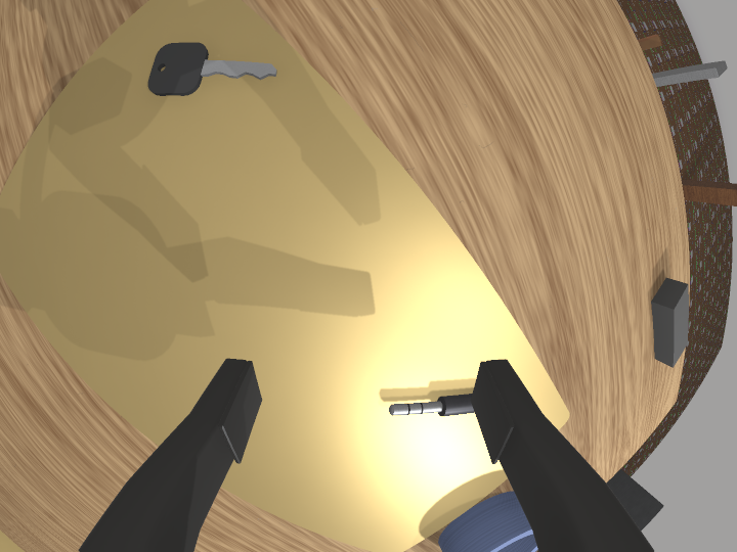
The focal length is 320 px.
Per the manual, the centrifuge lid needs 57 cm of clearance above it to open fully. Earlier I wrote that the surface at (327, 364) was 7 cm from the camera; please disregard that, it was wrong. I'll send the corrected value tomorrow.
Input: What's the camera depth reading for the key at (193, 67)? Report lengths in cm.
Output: About 10 cm
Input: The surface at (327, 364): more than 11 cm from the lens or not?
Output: Yes
